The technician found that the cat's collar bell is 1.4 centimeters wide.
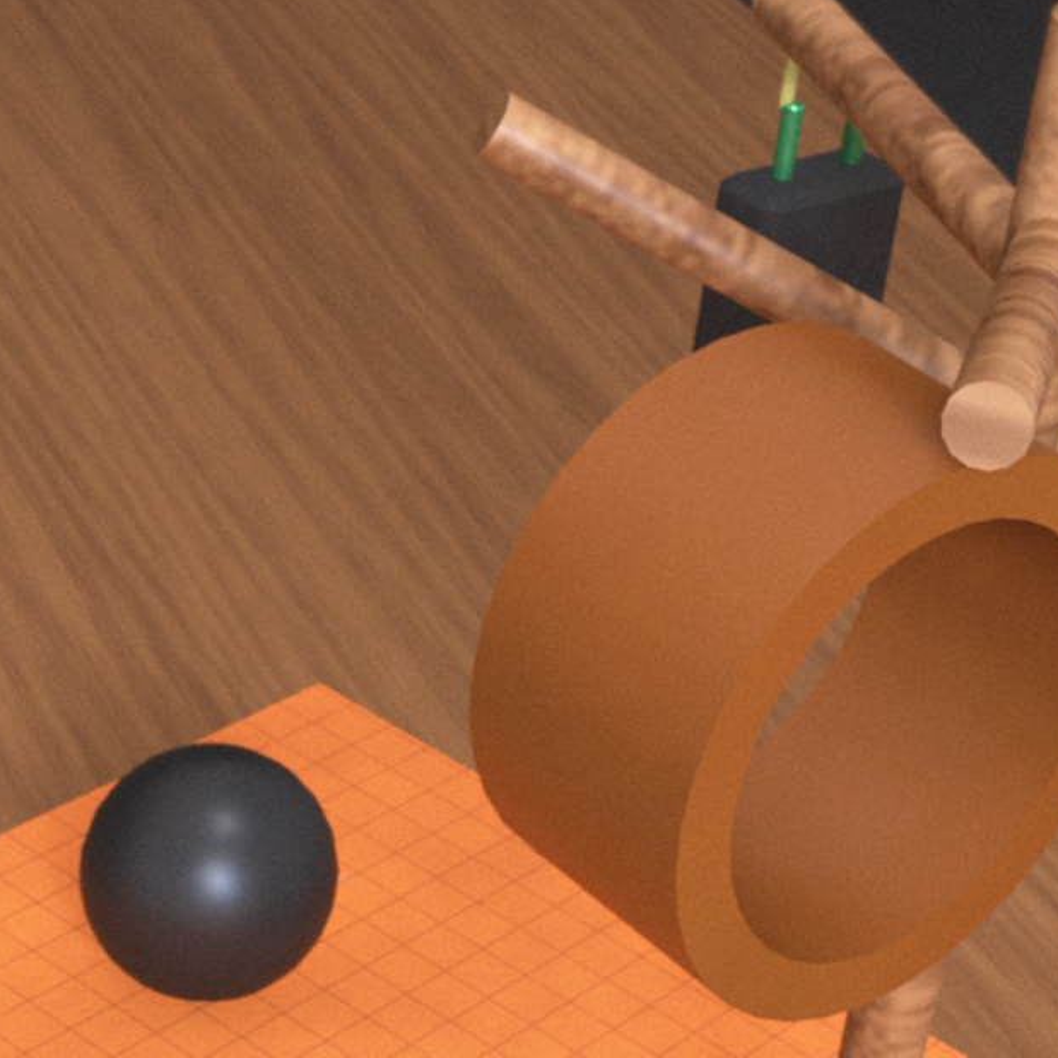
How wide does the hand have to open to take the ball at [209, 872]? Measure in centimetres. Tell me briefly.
6 centimeters, roughly.

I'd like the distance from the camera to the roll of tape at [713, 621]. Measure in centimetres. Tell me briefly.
Looks like 49 centimeters.

